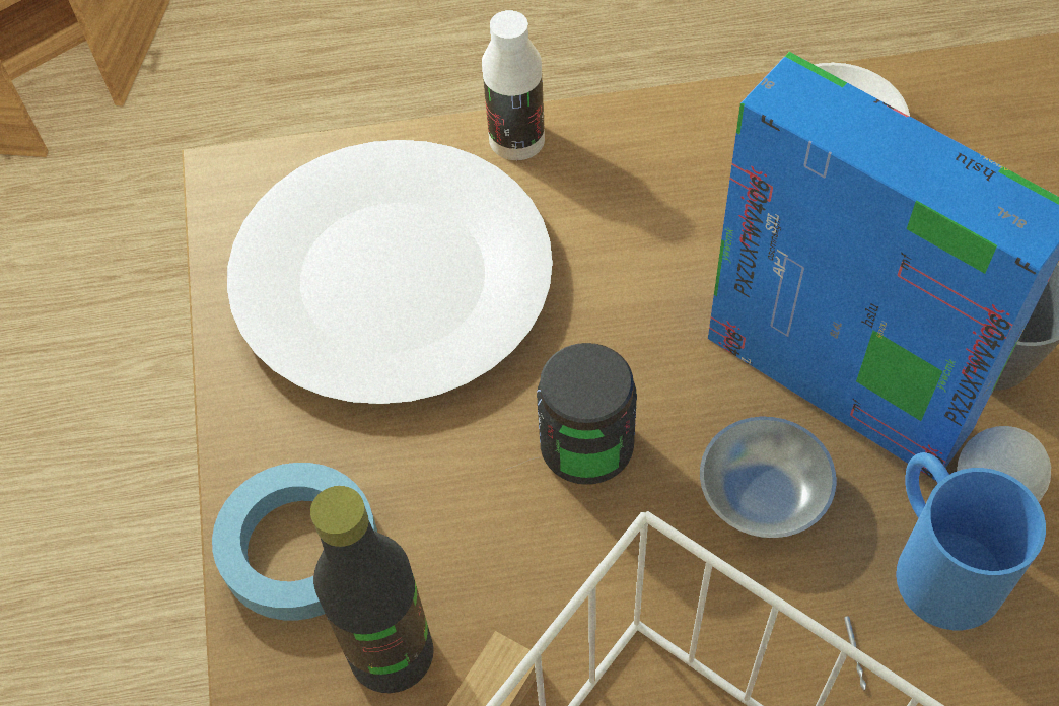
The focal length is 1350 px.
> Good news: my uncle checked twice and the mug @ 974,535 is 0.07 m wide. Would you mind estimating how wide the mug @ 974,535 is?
0.07 m
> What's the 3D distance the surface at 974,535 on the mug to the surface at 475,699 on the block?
0.307 m
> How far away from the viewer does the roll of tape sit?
0.783 m
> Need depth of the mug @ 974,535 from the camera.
0.796 m
